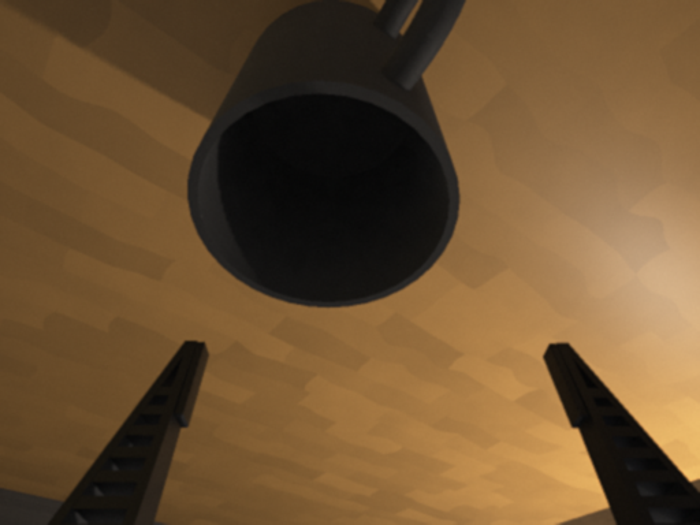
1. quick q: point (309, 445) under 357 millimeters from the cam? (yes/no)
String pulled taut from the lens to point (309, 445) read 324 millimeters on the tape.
yes
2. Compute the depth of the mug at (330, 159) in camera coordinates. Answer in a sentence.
The depth is 164 millimeters.
